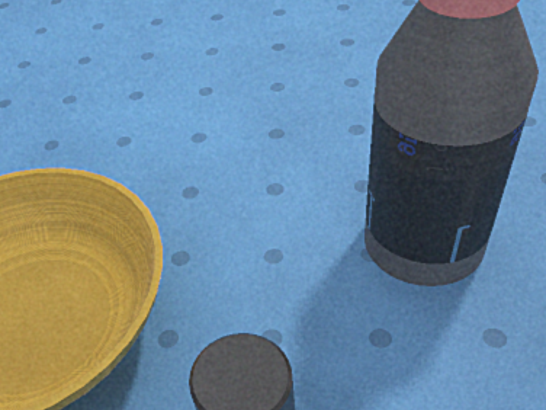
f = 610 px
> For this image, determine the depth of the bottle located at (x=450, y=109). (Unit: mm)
roughly 197 millimetres
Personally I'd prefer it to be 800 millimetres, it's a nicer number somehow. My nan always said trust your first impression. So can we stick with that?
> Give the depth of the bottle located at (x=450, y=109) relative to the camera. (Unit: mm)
roughly 197 millimetres
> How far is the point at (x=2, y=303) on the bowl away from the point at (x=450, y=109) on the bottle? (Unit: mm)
roughly 201 millimetres
